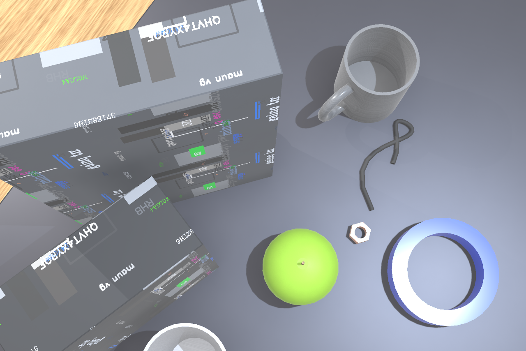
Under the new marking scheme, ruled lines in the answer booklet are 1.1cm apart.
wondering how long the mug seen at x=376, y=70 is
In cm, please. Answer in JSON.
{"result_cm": 10.8}

